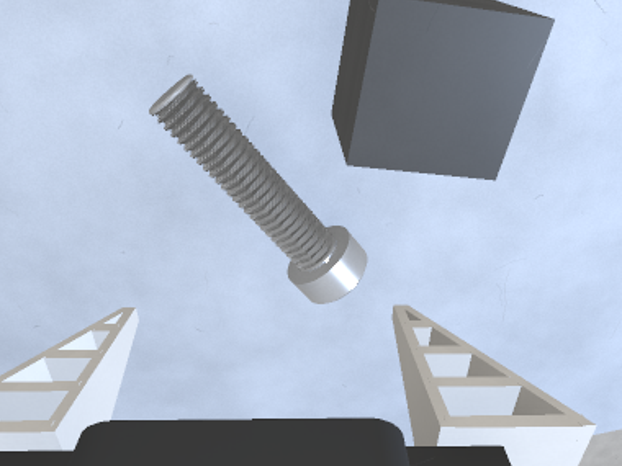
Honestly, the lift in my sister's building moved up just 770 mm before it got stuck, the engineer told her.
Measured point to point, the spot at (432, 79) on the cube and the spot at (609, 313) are 184 mm apart.
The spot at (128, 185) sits 192 mm from the camera.
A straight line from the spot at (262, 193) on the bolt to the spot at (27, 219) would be 104 mm long.
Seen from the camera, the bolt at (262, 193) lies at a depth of 171 mm.
